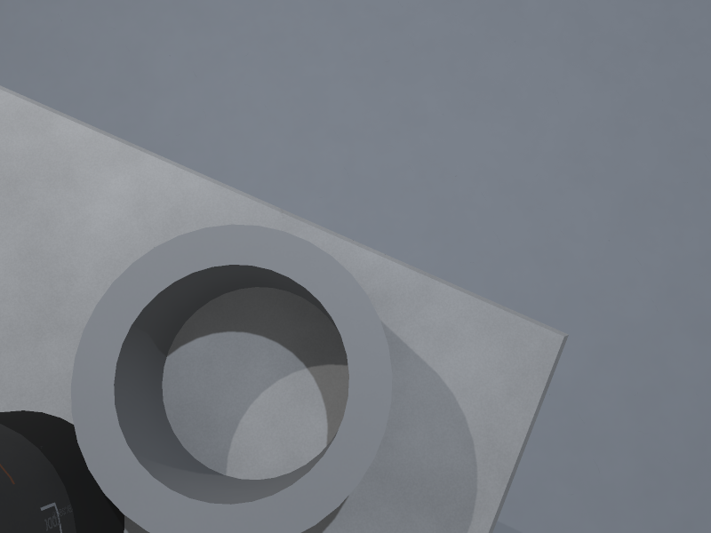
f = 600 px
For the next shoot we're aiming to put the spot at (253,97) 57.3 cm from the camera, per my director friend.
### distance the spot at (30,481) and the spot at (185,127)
Approximately 81.9 cm.

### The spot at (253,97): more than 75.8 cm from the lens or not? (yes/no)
Yes.

